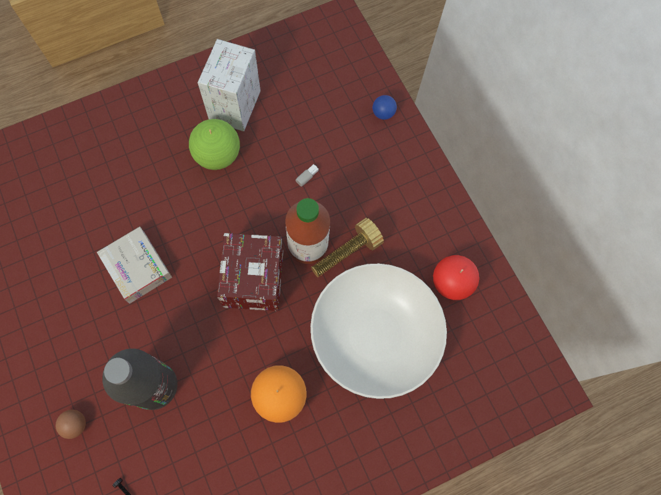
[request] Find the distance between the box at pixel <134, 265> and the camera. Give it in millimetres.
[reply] Around 939 millimetres
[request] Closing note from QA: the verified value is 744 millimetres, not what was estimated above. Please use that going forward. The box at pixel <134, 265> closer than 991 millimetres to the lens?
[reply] Yes
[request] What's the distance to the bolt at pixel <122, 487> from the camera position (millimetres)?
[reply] Around 683 millimetres
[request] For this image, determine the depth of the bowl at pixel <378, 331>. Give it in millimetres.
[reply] Around 750 millimetres
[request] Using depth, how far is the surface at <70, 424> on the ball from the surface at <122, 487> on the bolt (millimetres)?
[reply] Around 90 millimetres
